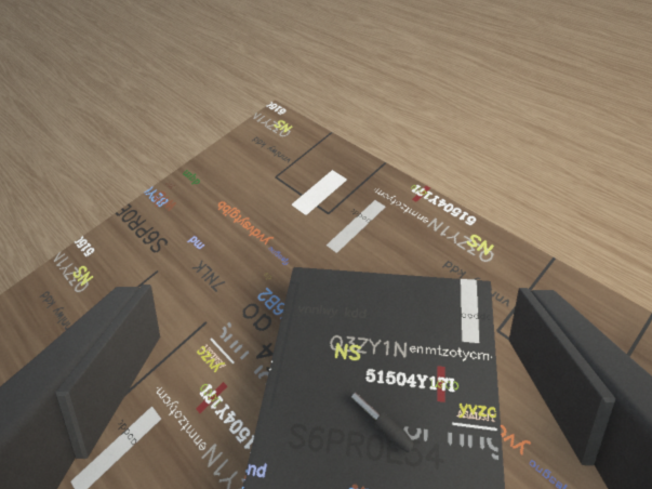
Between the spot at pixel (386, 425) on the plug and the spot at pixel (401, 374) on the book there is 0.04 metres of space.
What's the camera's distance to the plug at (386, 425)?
0.291 metres.
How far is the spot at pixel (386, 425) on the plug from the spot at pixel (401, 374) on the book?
0.04 metres.
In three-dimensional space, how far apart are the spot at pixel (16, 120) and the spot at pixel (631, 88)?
3.463 metres.
